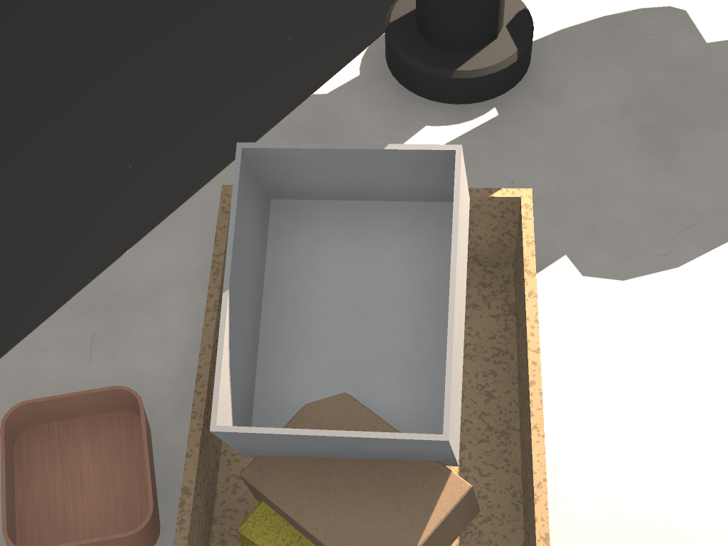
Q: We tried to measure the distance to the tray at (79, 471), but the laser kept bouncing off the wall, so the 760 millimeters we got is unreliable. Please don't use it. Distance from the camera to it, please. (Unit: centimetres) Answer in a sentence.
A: It's about 82.9cm away.
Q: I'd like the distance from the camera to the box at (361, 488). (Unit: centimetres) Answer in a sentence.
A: It's about 75.1cm away.
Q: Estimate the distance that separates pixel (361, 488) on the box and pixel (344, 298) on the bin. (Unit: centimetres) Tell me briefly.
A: approx 11.7cm
